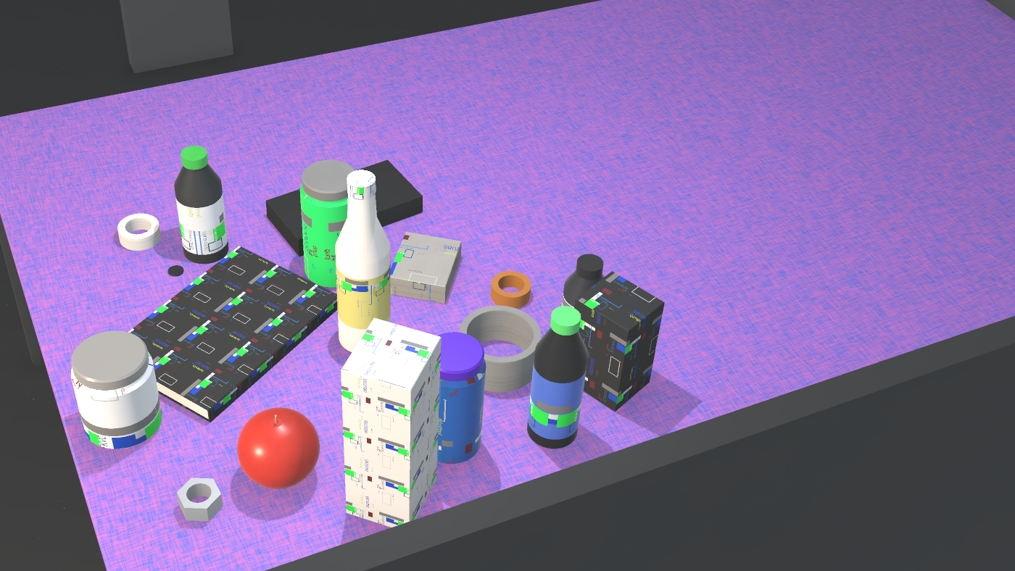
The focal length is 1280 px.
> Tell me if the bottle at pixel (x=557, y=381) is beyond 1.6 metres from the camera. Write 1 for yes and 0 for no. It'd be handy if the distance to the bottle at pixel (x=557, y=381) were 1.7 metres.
0
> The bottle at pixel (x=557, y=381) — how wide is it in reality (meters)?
approximately 0.05 metres
